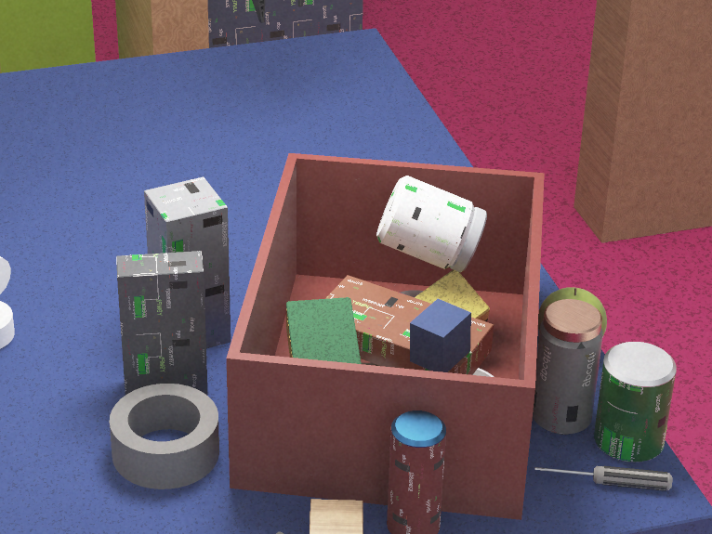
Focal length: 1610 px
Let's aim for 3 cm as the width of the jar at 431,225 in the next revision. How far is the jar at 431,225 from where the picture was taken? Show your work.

Real size ~ 11.0 cm
Edges: (386, 206), (478, 243)
Apparent size = sqrt((478 - 386)**2 + (243 - 206)**2) = 99 px
Distance = focal length * real size / apparent size = 1610 * 11.0 / 99 = 178.9 cm
